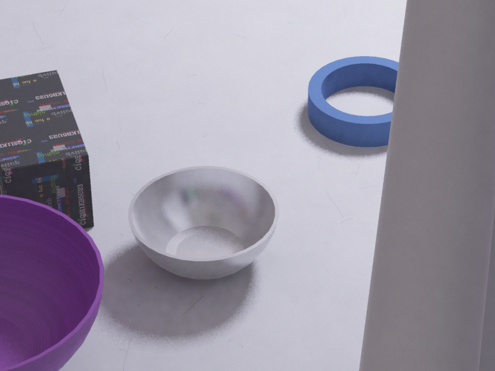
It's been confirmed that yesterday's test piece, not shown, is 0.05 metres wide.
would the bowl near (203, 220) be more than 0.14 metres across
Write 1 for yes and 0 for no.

0

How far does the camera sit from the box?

1.51 metres

